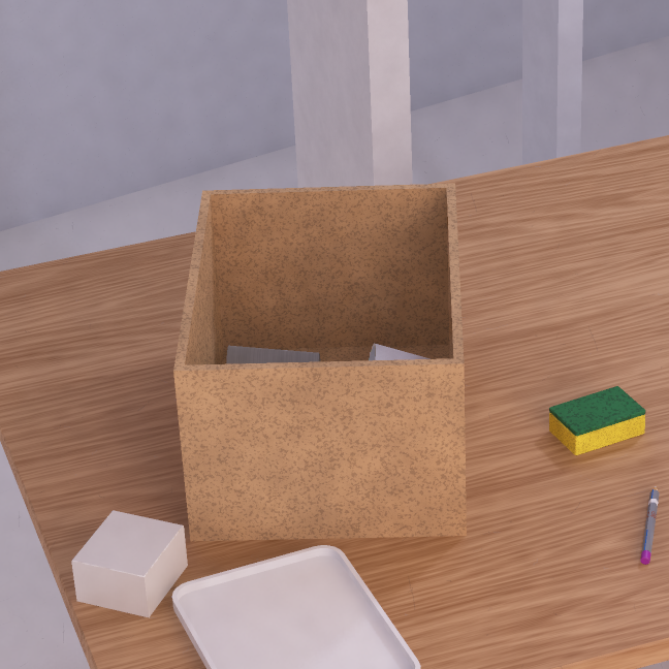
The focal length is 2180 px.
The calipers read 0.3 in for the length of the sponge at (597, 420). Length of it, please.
I think there's been a mix-up: it looks like 0.3 feet, not 0.3 in.
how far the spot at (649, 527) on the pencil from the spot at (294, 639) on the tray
1.4 feet
